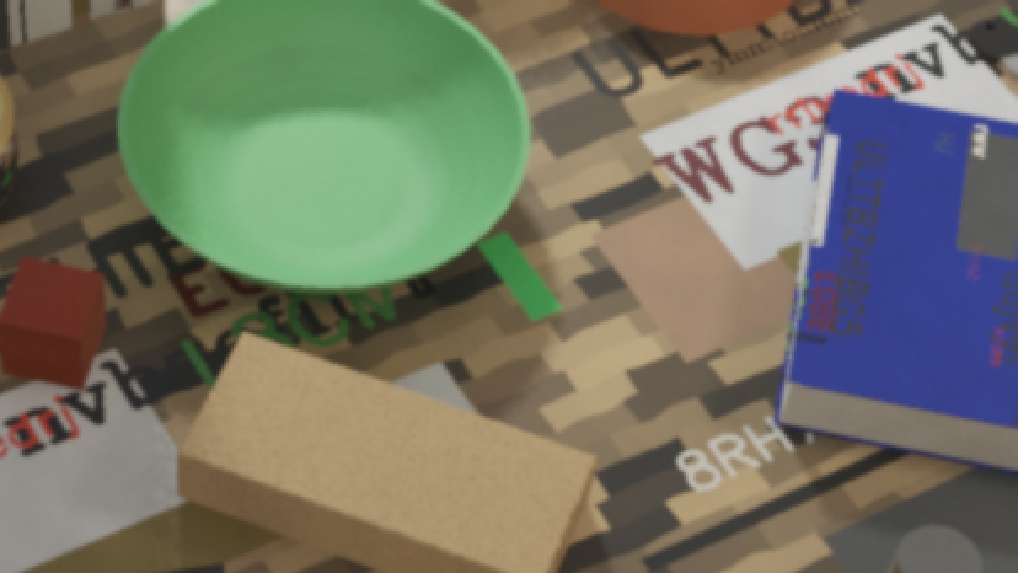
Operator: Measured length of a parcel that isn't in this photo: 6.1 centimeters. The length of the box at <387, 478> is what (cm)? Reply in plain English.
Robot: Looks like 14.3 centimeters.
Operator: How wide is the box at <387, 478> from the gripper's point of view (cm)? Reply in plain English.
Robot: It measures about 6.6 centimeters.
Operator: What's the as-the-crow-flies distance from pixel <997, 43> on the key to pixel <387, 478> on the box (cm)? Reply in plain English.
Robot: Roughly 36.2 centimeters.
